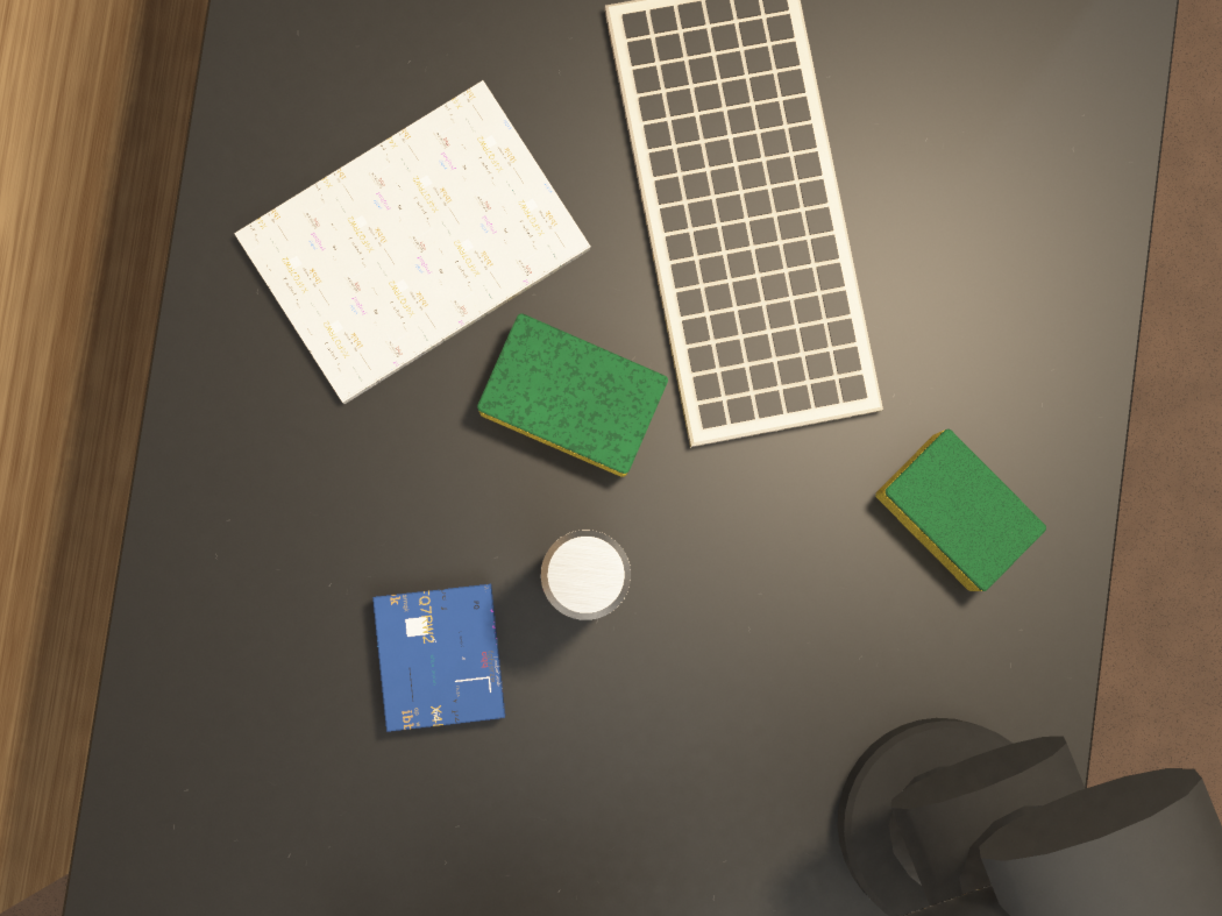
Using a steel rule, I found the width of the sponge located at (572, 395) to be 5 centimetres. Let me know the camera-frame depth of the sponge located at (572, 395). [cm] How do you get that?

Actual size ≈ 5.0 cm (your figure)
Opposite edges: (550, 444), (594, 344)
Size in pixels = sqrt((594 - 550)^2 + (444 - 344)^2) = 109 px
Focal length ≈ 1820 px
Distance from the camera = focal length * actual size / size in pixels = 1820 * 5.0 / 109 = 83.5 cm
